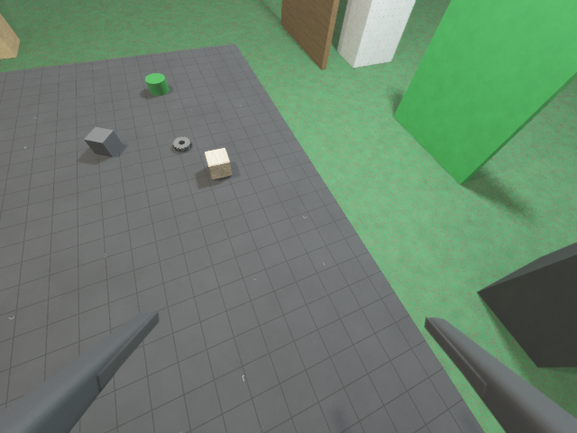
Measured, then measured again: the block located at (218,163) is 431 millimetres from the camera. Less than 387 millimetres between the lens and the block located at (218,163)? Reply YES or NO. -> NO
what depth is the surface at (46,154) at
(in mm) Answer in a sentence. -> It's 461 millimetres away.
